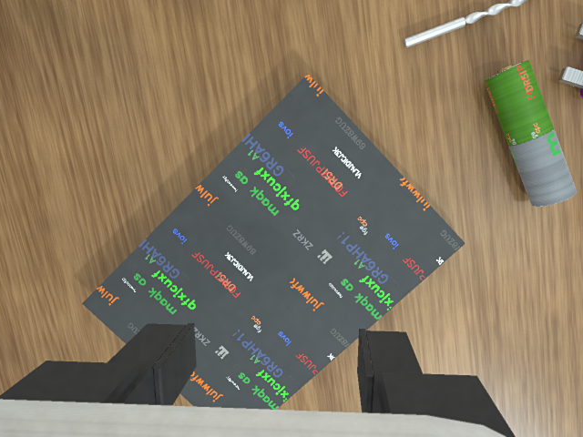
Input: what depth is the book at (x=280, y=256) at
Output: Approximately 20 centimetres.
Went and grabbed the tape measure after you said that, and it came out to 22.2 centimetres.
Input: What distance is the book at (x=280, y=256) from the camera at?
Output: 22.2 centimetres.
